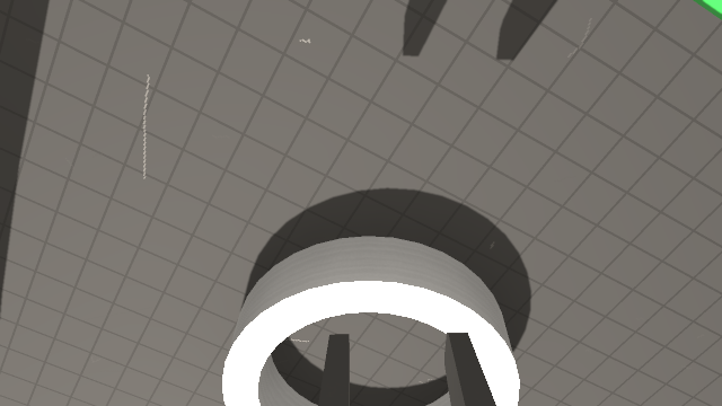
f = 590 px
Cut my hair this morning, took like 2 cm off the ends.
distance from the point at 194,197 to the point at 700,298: 18 cm
